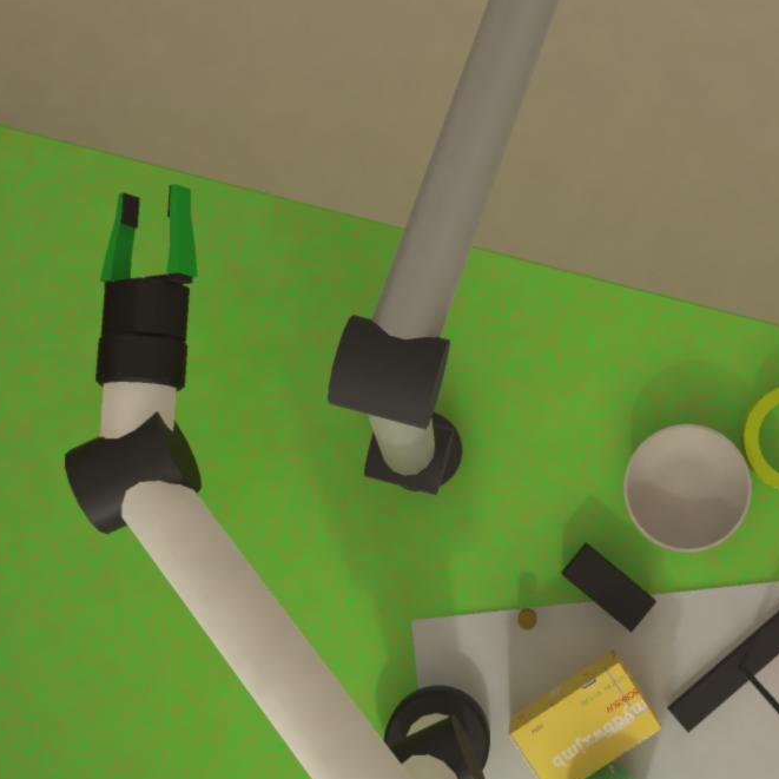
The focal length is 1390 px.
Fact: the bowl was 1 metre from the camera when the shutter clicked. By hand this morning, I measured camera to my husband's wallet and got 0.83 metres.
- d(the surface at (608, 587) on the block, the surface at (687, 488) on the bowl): 0.09 metres
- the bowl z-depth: 1 metre
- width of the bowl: 0.09 metres
